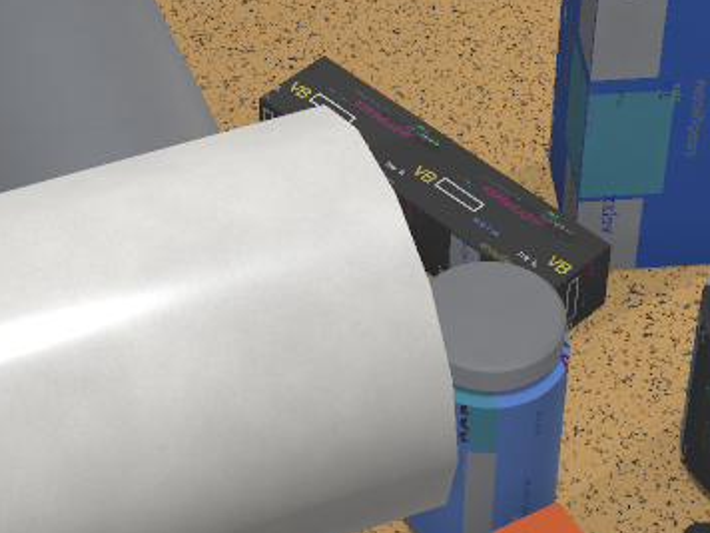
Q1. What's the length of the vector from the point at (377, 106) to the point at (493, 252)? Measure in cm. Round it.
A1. 11 cm

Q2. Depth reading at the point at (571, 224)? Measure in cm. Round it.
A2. 112 cm

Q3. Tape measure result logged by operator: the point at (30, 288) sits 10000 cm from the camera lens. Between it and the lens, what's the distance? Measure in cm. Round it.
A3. That 10000 cm doesn't fit this picture. I'd estimate 57 cm.

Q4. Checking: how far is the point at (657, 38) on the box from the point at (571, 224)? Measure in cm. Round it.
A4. 11 cm

